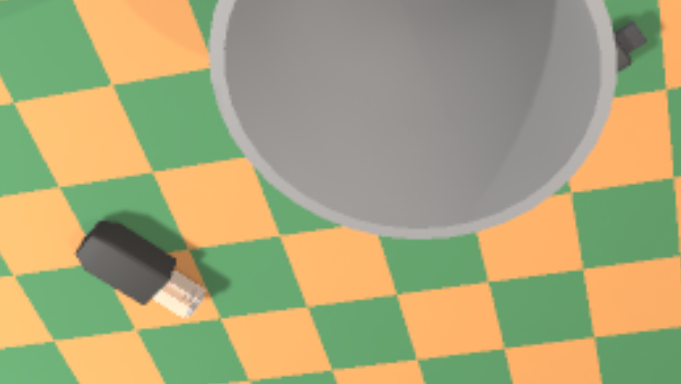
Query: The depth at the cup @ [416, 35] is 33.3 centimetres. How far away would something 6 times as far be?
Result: 199.8 centimetres.
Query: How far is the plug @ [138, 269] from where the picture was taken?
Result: Around 43.4 centimetres.
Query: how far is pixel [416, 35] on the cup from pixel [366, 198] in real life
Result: Around 8.4 centimetres.
